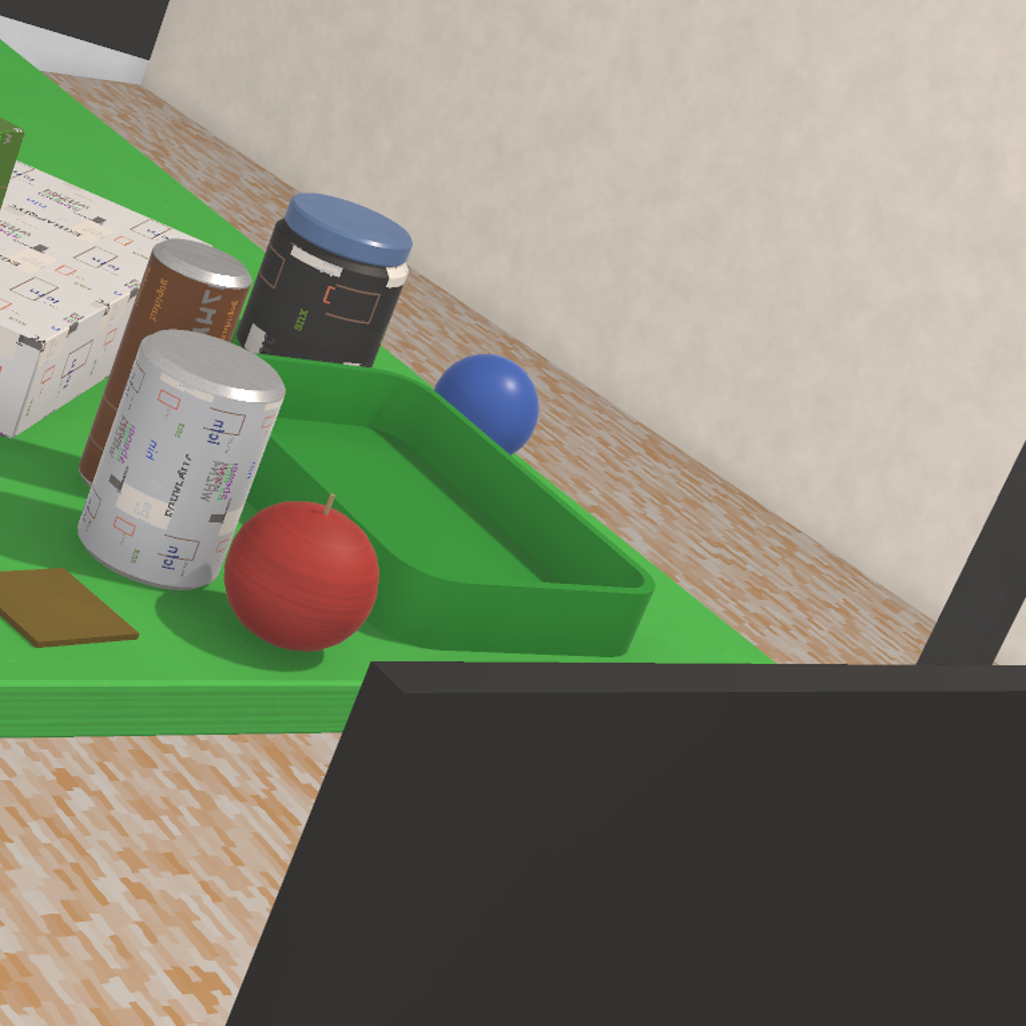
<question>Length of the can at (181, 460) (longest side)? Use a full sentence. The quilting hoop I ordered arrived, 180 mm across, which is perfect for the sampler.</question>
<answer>The span of the can at (181, 460) along its longest direction is 126 mm.</answer>
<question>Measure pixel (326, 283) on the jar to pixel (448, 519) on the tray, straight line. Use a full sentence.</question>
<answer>The straight-line distance between pixel (326, 283) on the jar and pixel (448, 519) on the tray is 190 mm.</answer>
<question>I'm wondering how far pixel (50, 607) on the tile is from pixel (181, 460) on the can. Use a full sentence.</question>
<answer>Measured in 3D, the distance from pixel (181, 460) on the can to pixel (50, 607) on the tile is 98 mm.</answer>
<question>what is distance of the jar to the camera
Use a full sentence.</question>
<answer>In camera coordinates, the jar has a depth of 1565 mm.</answer>
